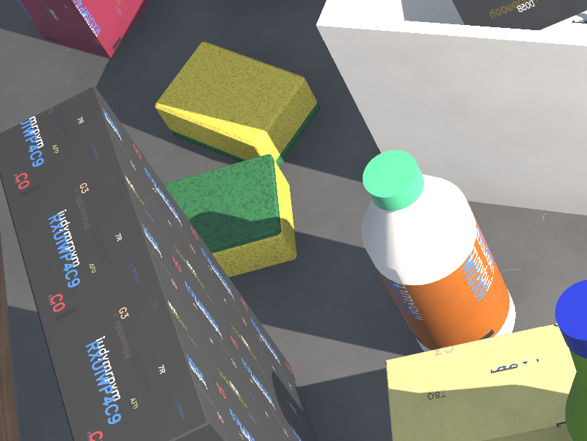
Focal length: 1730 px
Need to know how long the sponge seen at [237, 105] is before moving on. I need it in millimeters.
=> ~96 millimeters
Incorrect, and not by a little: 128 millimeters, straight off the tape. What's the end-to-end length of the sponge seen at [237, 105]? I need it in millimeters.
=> 128 millimeters
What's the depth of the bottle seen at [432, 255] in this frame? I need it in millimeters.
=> ~1227 millimeters
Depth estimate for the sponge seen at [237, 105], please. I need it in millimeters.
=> ~1508 millimeters
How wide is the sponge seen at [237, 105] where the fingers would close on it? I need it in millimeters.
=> ~89 millimeters
